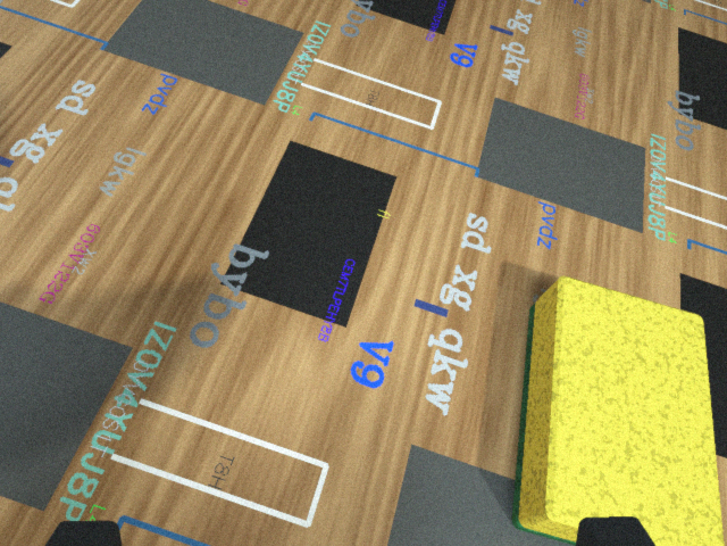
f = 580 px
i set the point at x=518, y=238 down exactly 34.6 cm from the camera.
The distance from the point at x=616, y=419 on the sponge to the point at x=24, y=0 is 42.8 cm.
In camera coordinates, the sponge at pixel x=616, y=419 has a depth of 25.7 cm.
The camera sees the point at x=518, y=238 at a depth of 34.6 cm.
